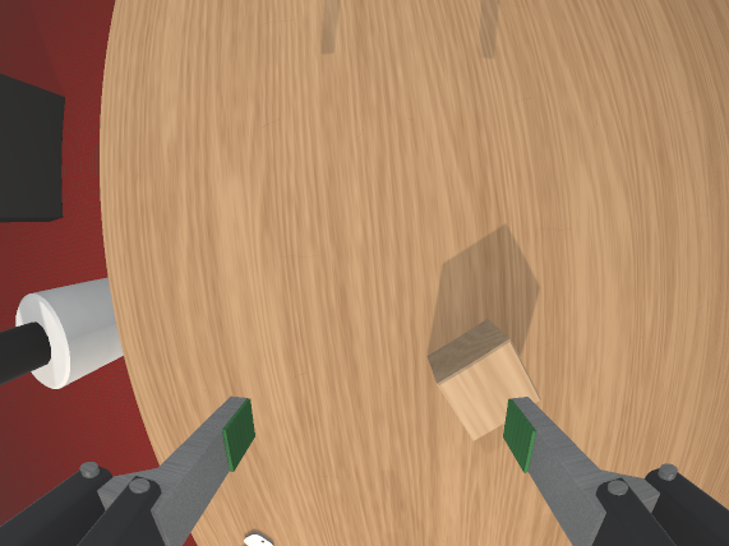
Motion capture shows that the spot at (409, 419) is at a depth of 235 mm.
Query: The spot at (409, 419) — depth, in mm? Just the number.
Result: 235
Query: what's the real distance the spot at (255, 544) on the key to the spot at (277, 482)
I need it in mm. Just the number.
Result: 89
